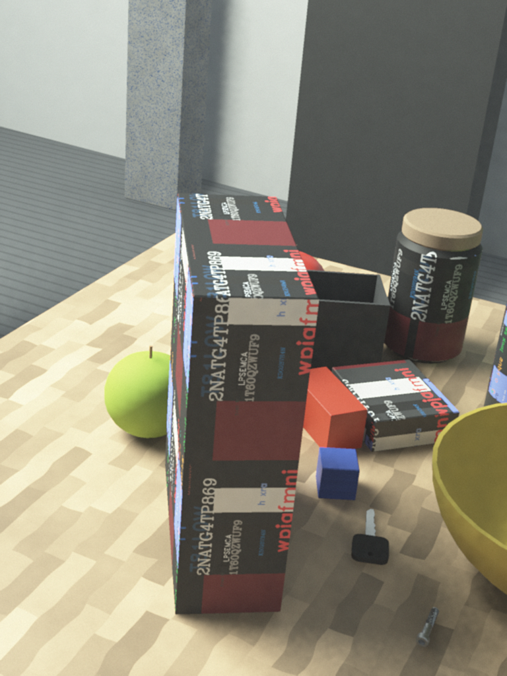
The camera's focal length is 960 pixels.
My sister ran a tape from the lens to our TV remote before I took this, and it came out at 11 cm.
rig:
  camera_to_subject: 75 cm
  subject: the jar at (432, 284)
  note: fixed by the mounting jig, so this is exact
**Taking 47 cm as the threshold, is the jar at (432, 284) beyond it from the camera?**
Yep

